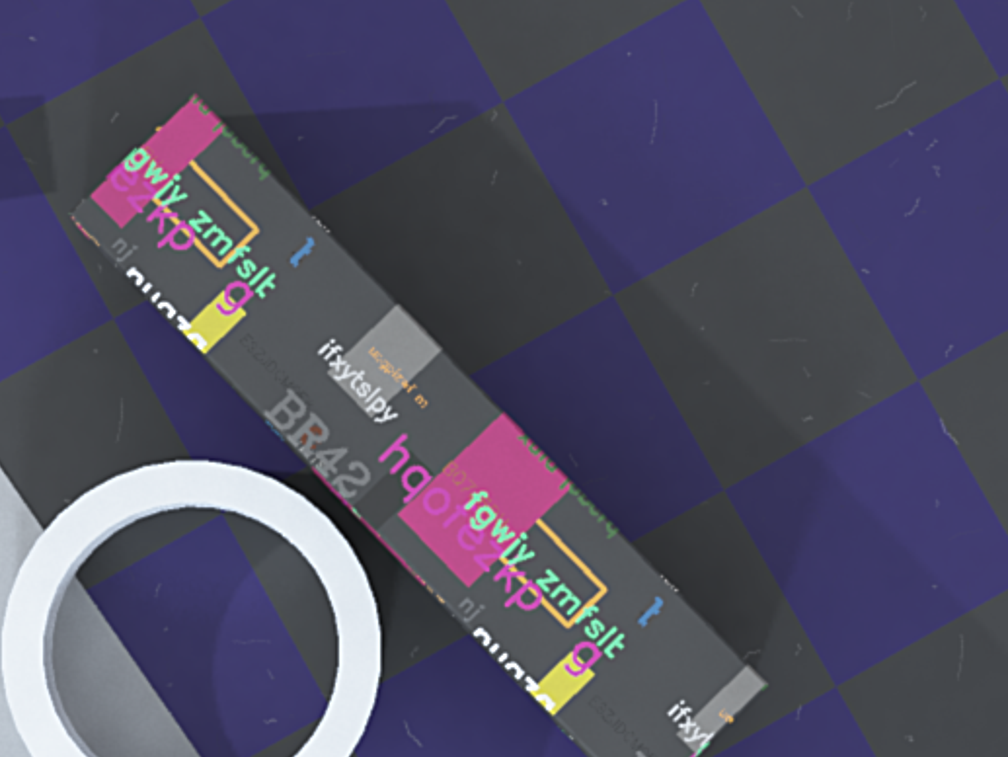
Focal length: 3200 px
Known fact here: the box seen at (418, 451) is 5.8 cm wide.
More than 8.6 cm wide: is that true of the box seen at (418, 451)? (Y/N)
N
